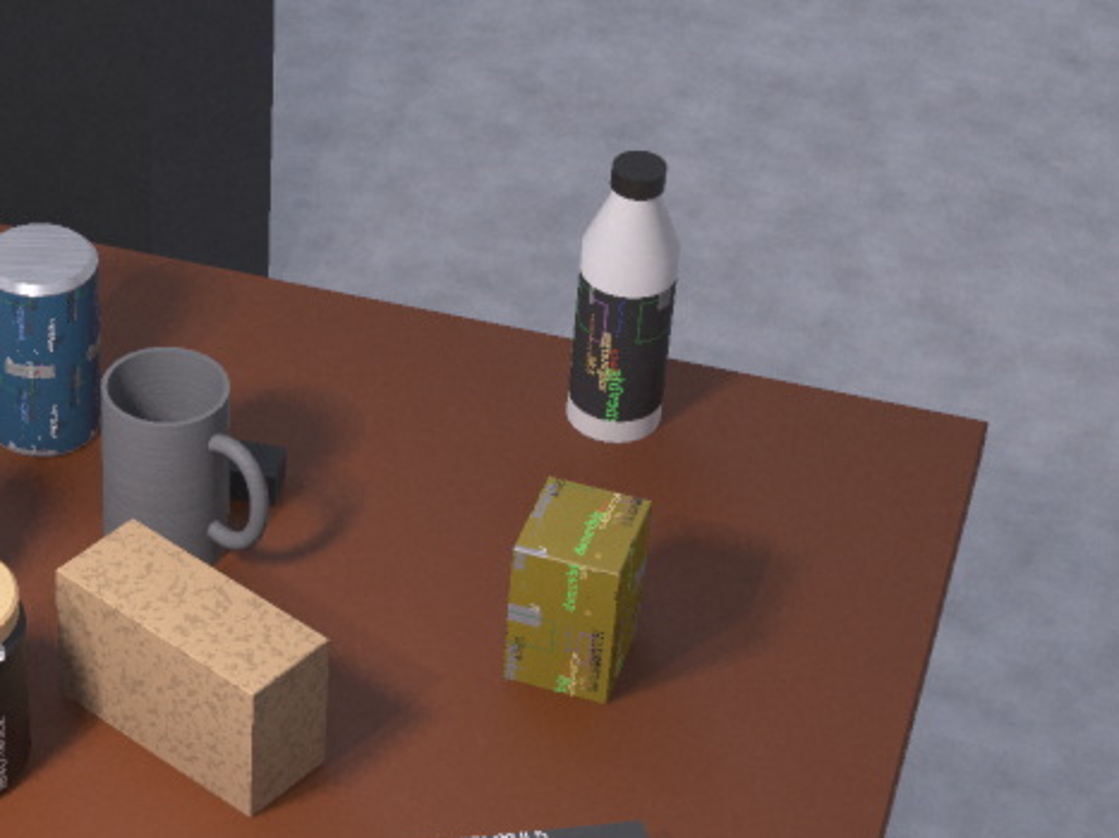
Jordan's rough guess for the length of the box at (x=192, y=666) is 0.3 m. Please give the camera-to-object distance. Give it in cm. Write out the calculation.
True size ≈ 16.4 cm
Edges: (55, 572), (322, 750)
Apparent size = √((322 - 55)² + (750 - 572)²) = 321 px
Focal length ≈ 3450 px
Distance = focal length × true size / apparent size = 3450 × 16.4 / 321 = 176.3 cm
